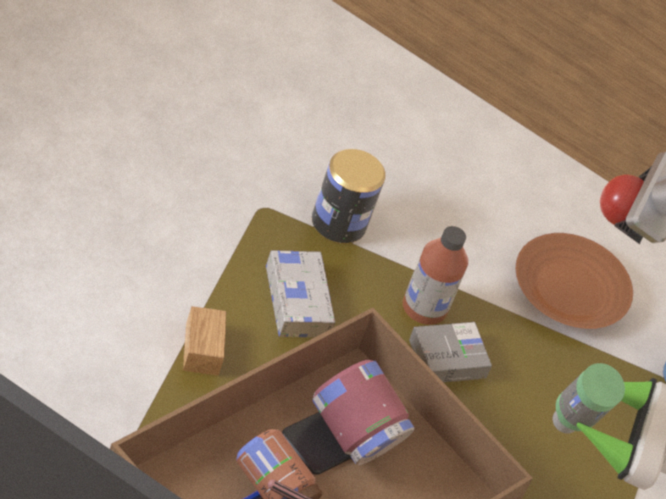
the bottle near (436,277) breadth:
0.06 m
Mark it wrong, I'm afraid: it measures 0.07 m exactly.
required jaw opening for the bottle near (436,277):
0.07 m
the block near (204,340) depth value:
3.27 m
